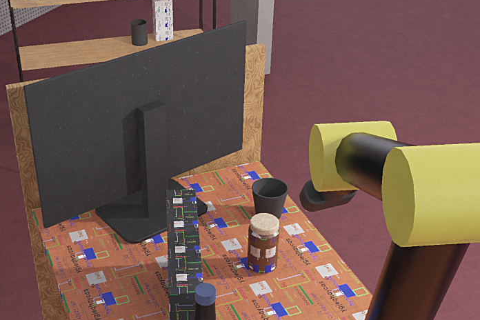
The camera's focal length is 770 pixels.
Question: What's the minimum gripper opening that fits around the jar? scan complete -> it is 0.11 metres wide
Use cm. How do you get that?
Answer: Actual span ≈ 11.0 cm (given)
So the width is 11.0 cm.
